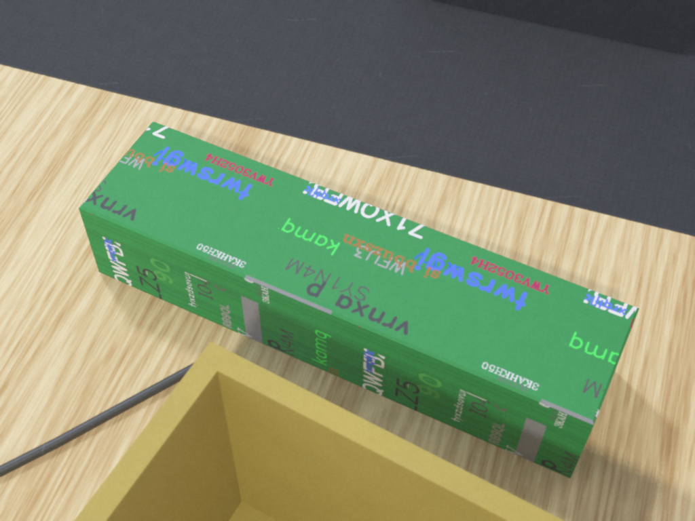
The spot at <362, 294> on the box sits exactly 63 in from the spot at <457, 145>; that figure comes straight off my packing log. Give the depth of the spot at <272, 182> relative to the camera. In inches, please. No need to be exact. 18
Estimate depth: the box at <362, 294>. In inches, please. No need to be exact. 17
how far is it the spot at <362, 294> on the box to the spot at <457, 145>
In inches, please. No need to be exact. 63
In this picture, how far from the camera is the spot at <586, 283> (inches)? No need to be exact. 19
